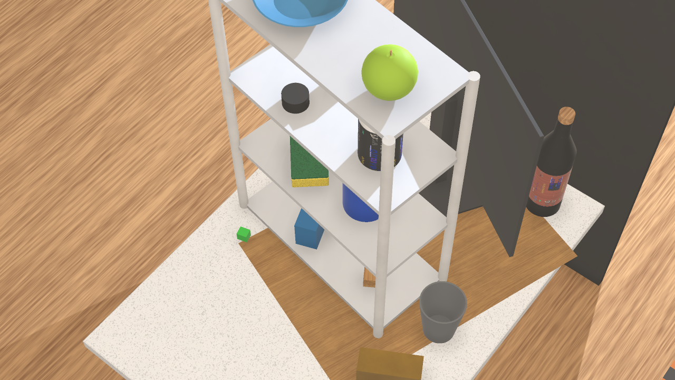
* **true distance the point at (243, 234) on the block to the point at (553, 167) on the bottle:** 64 cm.
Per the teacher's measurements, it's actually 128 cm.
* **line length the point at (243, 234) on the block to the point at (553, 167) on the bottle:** 128 cm.
